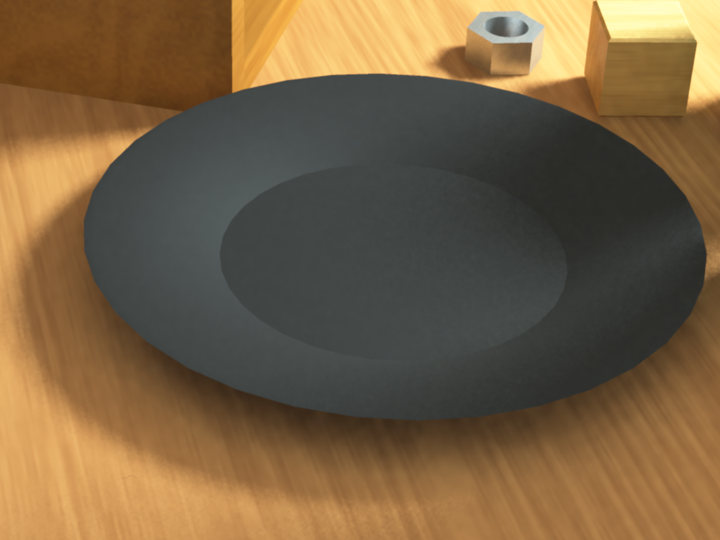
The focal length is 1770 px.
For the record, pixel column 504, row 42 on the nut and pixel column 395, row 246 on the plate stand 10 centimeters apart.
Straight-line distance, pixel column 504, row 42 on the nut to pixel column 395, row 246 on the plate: 10 centimeters.
